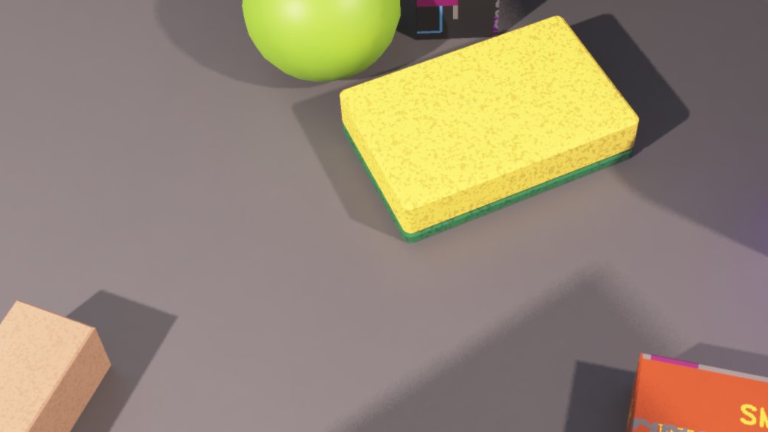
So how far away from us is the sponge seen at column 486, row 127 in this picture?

The sponge seen at column 486, row 127 sits about 520 millimetres away.

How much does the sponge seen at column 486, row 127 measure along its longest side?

113 millimetres end to end.

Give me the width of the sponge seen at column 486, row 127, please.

The sponge seen at column 486, row 127: about 74 millimetres.

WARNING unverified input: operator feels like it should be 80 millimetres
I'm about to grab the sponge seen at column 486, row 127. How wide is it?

I'd put it at 74 millimetres.

